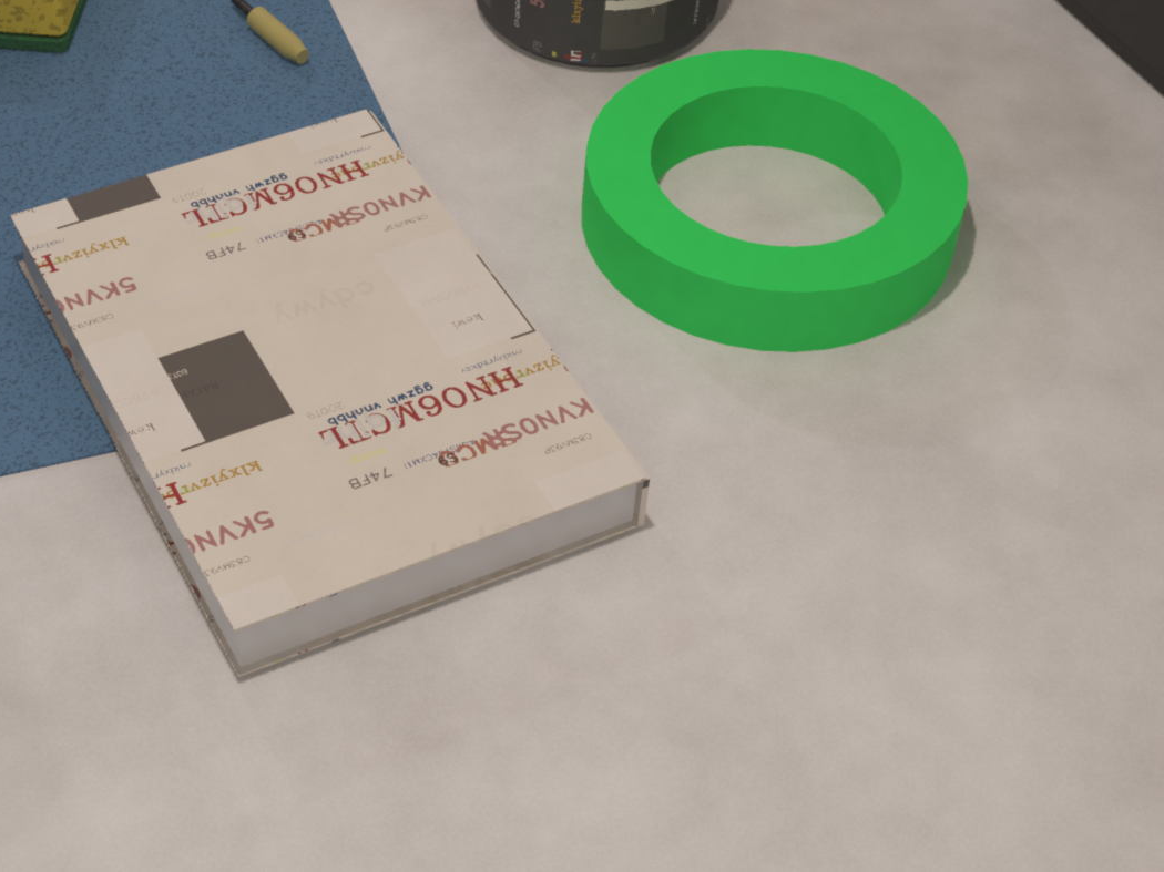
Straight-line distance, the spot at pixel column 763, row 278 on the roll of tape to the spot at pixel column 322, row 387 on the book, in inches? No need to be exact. It's about 5 inches.
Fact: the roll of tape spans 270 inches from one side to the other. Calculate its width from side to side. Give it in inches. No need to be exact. I think there's been a mix-up: it looks like 4 inches, not 270 inches.
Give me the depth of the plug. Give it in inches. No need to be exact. Around 28 inches.
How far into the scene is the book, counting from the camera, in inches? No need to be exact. It's 23 inches away.
